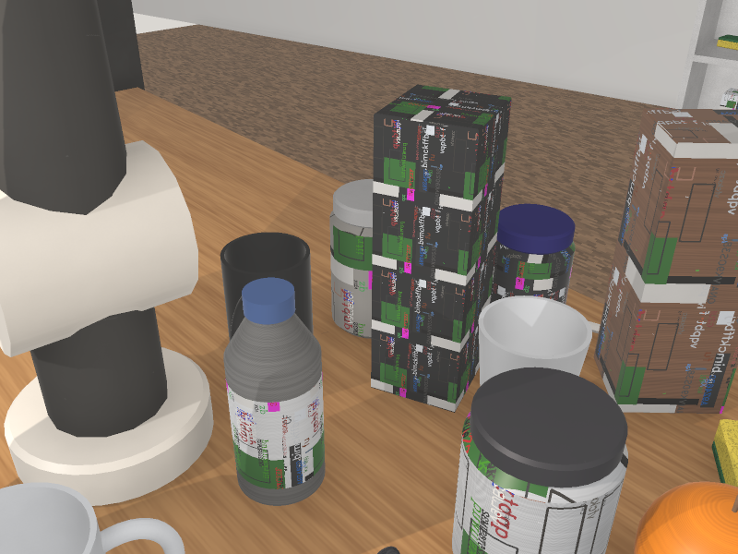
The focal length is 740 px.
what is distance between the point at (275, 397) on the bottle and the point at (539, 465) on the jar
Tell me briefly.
~15.5 centimeters

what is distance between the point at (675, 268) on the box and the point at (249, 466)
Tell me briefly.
It comes to 30.3 centimeters.

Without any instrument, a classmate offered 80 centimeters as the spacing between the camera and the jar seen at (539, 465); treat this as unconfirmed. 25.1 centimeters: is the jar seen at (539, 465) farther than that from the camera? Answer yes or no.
yes

